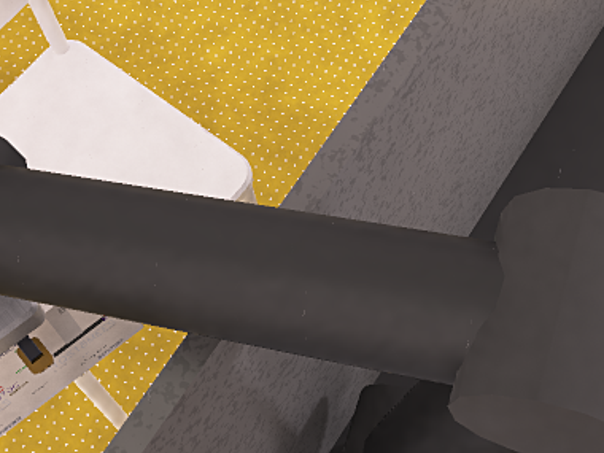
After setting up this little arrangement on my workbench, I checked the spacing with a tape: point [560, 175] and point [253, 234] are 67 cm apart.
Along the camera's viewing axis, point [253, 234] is 57 cm out.
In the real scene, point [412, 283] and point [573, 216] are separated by 8 cm, point to point.
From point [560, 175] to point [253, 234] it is 67 cm.
